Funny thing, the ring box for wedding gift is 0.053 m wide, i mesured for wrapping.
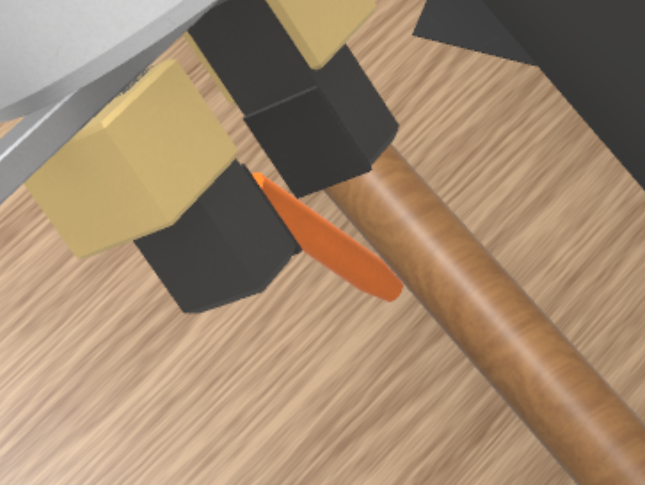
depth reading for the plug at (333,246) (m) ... 0.39
